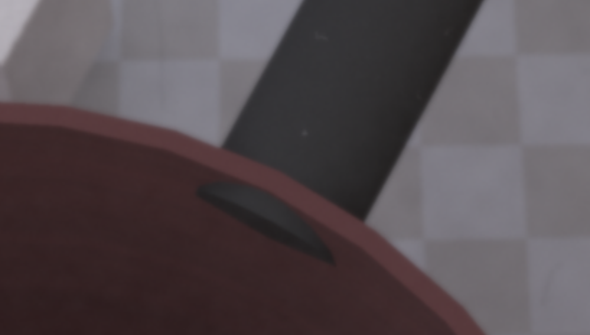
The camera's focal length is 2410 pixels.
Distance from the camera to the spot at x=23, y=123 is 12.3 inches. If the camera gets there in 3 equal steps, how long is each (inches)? 4.1 inches
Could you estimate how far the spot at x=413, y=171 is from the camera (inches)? About 16.3 inches
